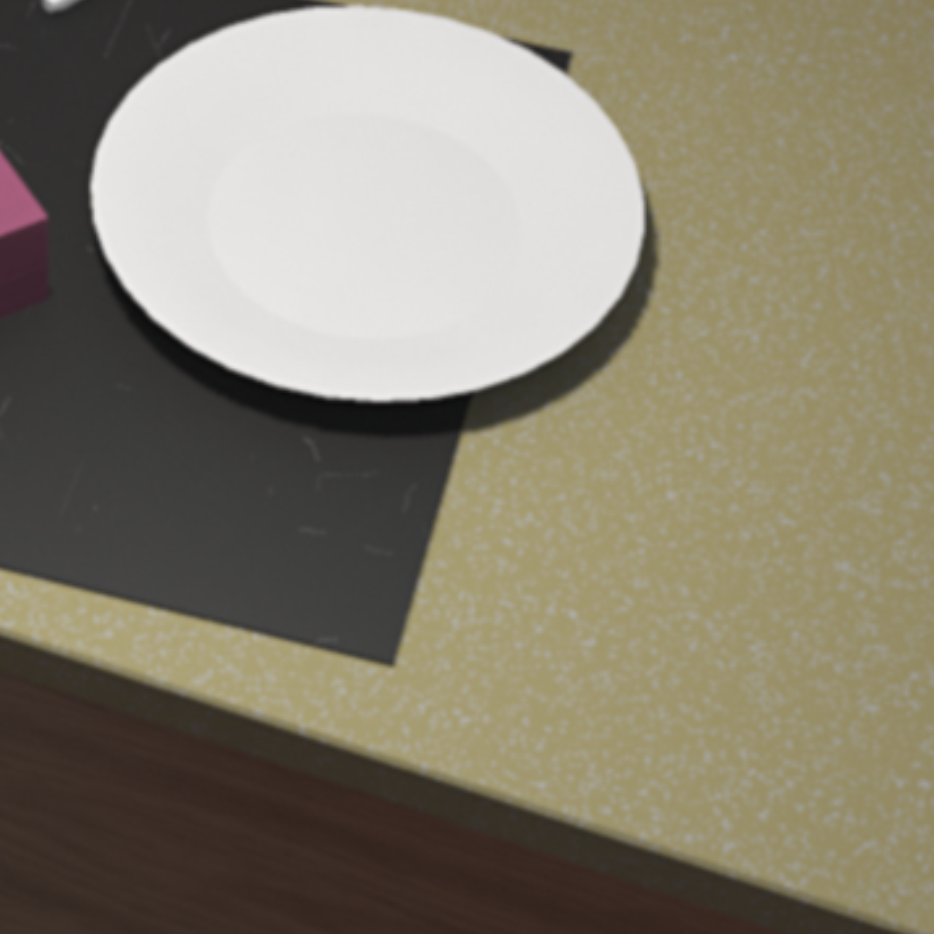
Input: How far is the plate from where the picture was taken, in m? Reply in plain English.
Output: It's roughly 1.36 m from the lens.
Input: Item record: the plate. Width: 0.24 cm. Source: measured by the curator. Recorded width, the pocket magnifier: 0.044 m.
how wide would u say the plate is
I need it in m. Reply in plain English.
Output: About 0.24 m, going by the photo. Is 0.24 cm a typo?
